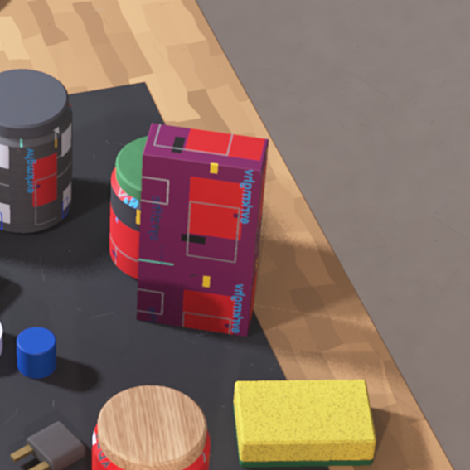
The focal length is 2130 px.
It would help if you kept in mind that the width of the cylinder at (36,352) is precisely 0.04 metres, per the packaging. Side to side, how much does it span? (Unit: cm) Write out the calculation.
True span ≈ 4.0 cm (your figure)
There's nothing to calculate: the width is 4.0 cm.
